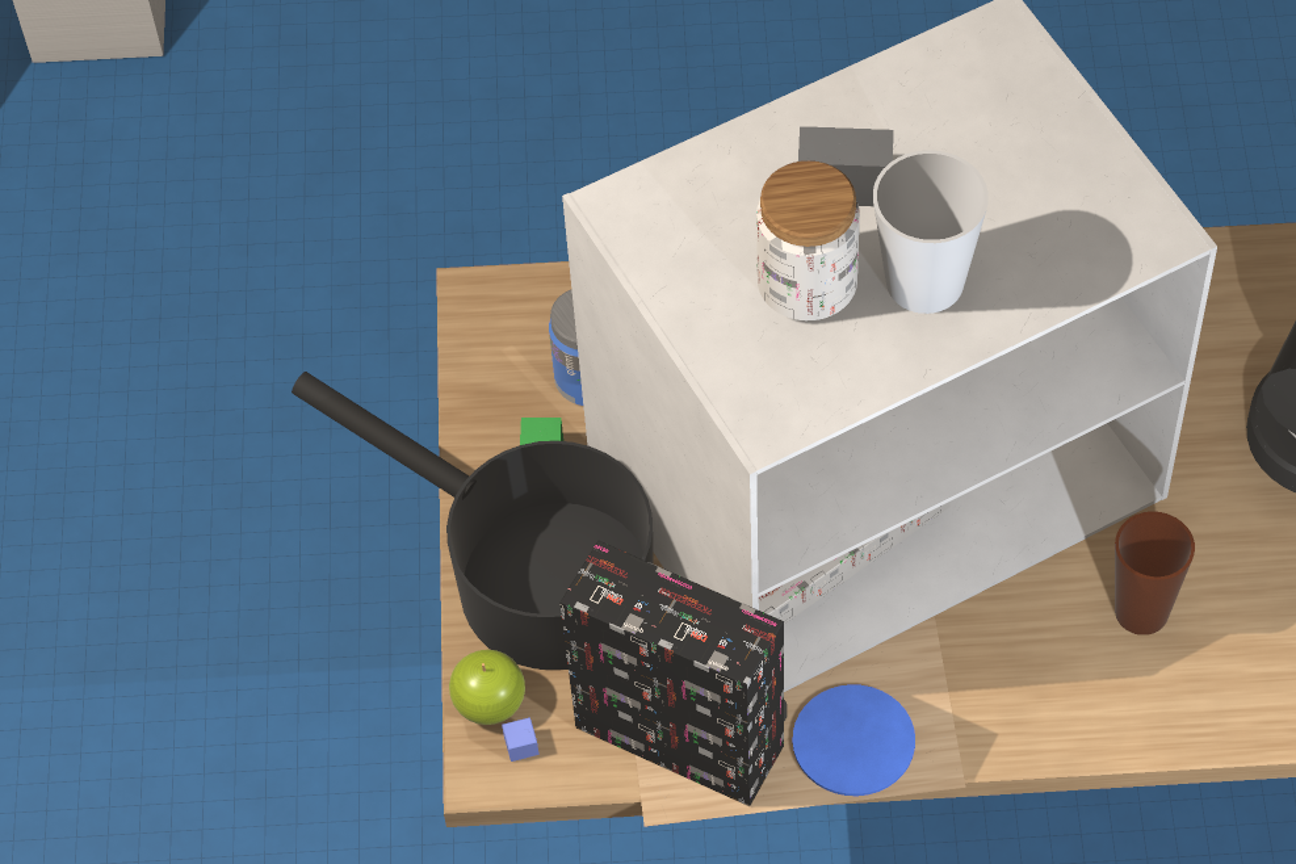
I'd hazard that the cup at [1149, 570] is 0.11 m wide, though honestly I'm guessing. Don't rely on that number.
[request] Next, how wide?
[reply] Approximately 0.06 m
